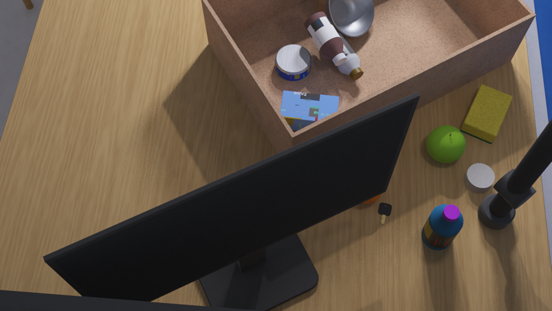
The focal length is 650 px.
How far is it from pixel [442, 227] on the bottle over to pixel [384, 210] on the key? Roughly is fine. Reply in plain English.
That's roughly 0.15 m.
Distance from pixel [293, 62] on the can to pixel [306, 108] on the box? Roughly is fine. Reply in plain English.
About 0.15 m.
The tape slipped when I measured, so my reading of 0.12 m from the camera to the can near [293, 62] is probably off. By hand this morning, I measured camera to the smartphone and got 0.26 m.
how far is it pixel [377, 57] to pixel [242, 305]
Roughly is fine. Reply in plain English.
That's roughly 0.66 m.
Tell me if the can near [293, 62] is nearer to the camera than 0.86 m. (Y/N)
N
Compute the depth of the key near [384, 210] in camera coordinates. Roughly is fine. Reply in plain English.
1.36 m from the camera.
